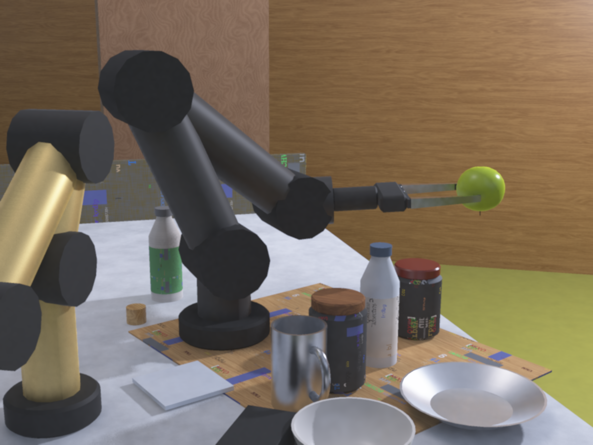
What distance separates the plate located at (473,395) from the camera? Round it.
95 cm
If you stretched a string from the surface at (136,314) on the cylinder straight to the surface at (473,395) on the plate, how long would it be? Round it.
54 cm
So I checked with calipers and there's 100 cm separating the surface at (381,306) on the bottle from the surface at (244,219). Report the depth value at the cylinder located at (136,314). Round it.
127 cm
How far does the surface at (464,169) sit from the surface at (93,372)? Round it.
306 cm
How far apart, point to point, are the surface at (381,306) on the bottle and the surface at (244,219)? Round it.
100 cm
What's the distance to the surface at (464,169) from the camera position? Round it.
388 cm
